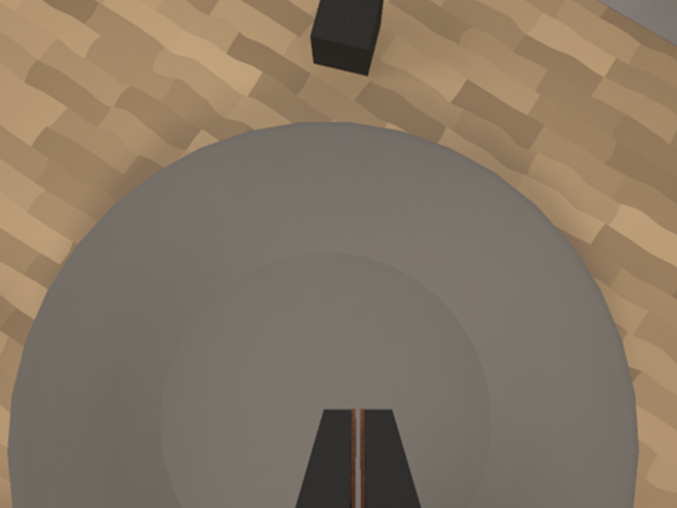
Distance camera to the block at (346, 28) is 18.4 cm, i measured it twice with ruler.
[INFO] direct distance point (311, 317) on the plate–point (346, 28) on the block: 9.5 cm
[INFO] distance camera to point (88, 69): 20.5 cm
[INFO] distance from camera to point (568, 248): 17.4 cm
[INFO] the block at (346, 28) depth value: 18.4 cm
